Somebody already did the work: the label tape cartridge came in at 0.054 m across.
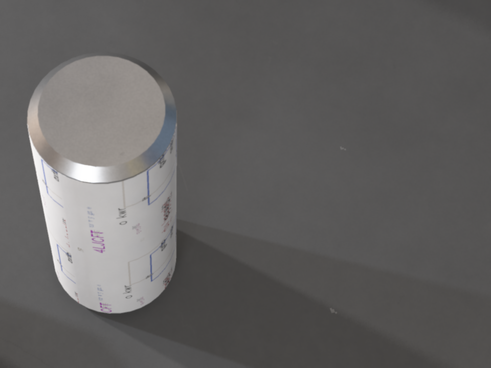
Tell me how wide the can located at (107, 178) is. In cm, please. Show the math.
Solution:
Distance ≈ 51.4 cm
Endpoints: (38, 182), (176, 182)
Apparent size = 176 − 38 = 138 px
Focal length ≈ 1390 px
Real size = distance × apparent size ÷ focal length = 51.4 × 138 ÷ 1390 = 5.1 cm
